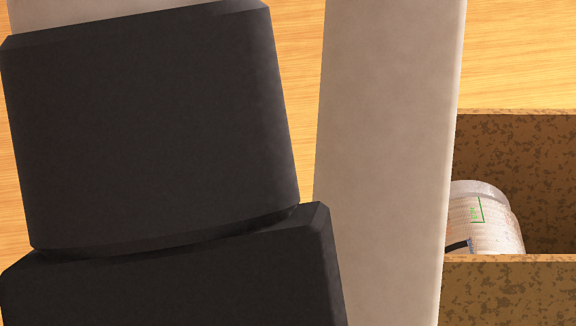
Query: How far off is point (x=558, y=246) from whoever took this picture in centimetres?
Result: 139.9
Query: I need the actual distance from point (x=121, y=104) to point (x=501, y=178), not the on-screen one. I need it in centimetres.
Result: 93.1
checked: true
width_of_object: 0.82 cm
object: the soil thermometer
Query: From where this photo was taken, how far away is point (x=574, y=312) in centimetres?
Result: 119.7
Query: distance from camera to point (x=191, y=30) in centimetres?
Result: 46.1
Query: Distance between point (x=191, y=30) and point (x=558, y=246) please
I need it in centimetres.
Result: 96.2
